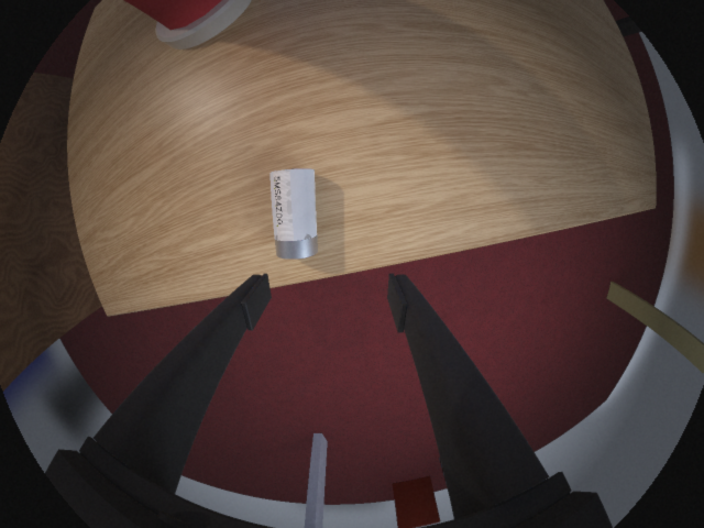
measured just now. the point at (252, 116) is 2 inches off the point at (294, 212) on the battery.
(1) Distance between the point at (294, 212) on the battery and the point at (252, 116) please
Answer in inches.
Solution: 2 inches
